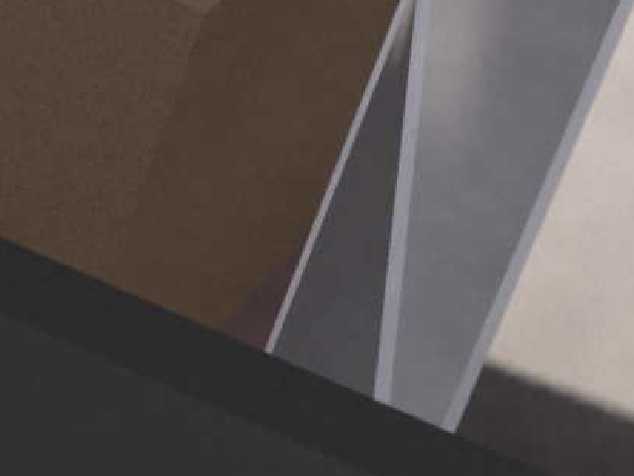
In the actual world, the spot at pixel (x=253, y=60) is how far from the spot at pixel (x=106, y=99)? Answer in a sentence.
It comes to 81 millimeters.
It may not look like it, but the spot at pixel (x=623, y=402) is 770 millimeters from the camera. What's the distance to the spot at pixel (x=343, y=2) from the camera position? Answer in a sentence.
That's 1554 millimeters.
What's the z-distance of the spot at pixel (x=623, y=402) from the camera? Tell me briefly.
Based on your figure, 770 millimeters.
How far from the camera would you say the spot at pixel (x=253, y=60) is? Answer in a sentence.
The depth is 1469 millimeters.
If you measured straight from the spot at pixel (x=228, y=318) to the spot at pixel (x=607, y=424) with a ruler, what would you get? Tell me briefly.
868 millimeters
